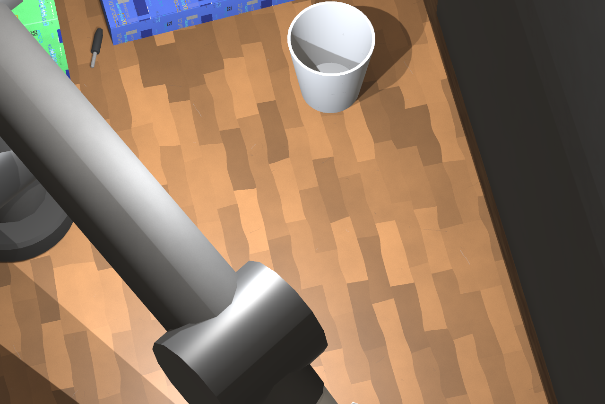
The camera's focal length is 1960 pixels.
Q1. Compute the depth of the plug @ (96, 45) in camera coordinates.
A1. Approx. 205 cm.

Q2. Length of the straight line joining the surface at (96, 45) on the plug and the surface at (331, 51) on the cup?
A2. Approx. 25 cm.

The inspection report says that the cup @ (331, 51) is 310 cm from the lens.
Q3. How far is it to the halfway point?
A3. 155 cm.

